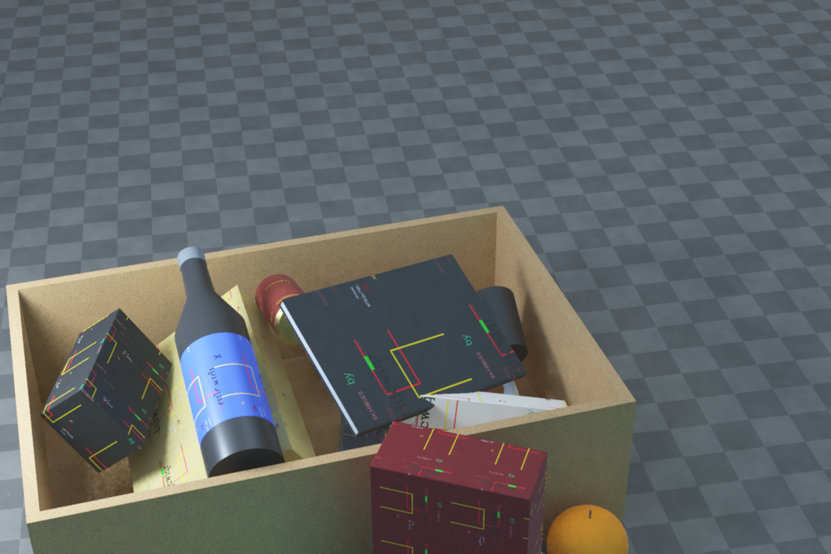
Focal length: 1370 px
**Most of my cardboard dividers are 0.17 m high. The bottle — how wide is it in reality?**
0.07 m.

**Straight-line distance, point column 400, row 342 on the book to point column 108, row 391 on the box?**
0.31 m.

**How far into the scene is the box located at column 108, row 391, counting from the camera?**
1.42 m.

